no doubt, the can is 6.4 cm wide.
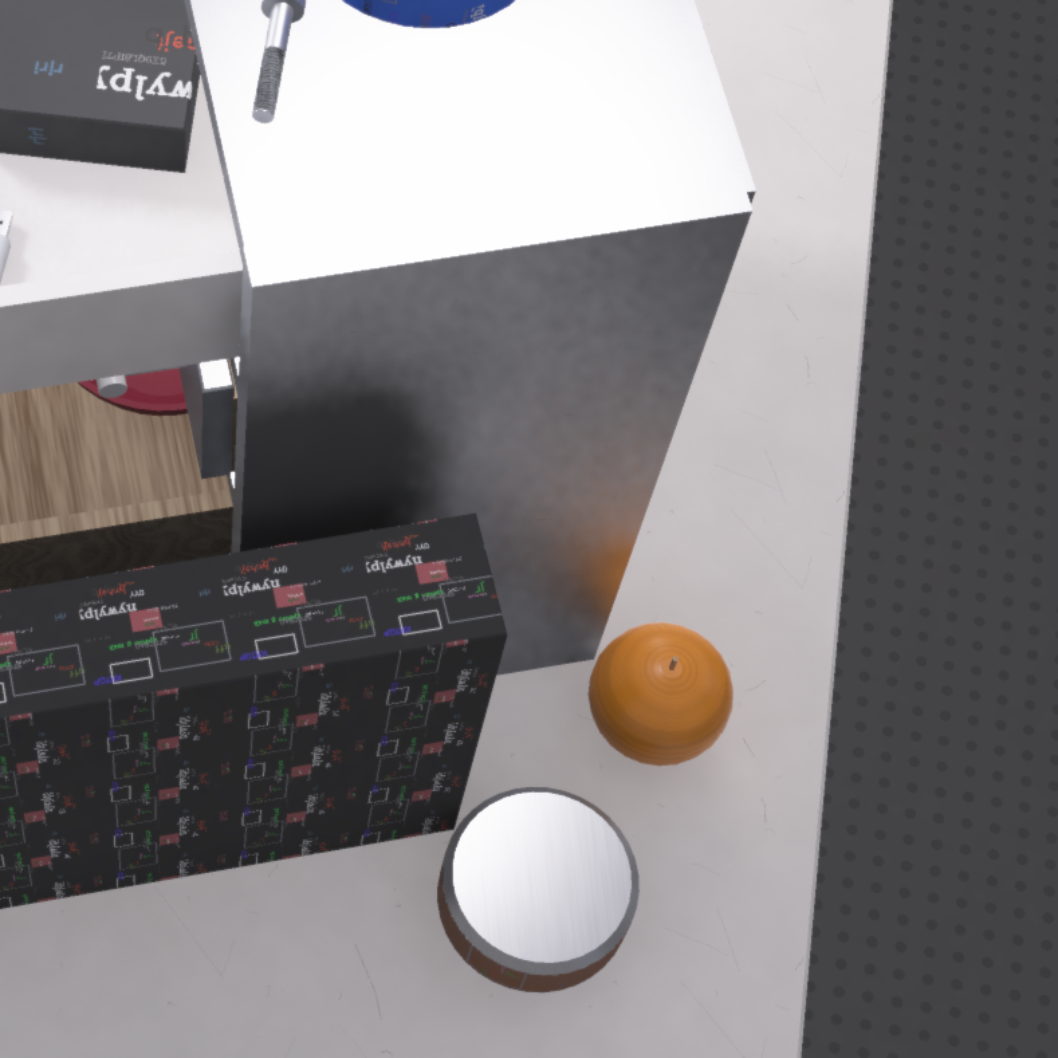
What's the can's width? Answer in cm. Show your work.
Actual size = 6.4 cm (as stated)
There's nothing to calculate: the width is 6.4 cm.
